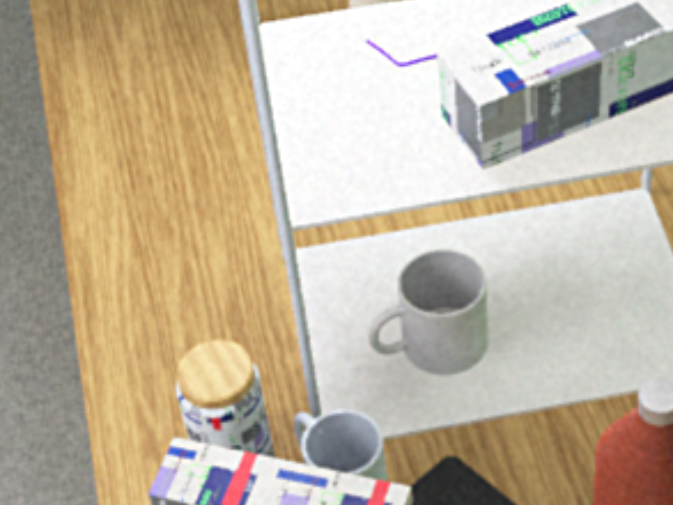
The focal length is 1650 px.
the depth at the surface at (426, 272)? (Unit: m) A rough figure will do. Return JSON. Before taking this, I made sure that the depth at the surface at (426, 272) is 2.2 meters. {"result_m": 2.2}
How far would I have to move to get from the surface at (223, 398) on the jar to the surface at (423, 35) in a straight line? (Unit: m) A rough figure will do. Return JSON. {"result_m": 0.5}
